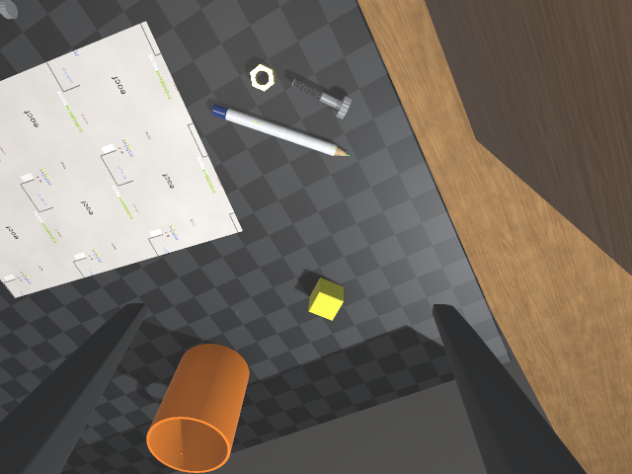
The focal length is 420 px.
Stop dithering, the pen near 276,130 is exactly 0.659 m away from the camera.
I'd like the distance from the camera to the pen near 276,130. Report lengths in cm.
65.9
